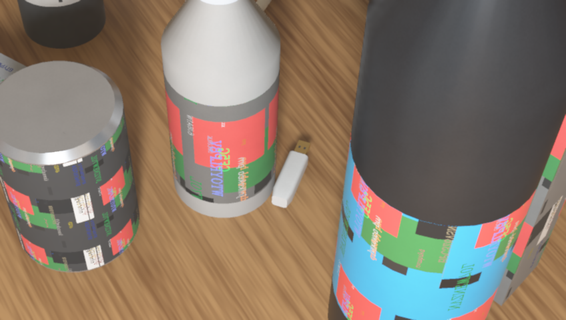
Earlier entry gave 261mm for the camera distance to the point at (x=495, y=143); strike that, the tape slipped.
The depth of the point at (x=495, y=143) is 368mm.
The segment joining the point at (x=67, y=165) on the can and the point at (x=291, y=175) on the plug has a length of 164mm.
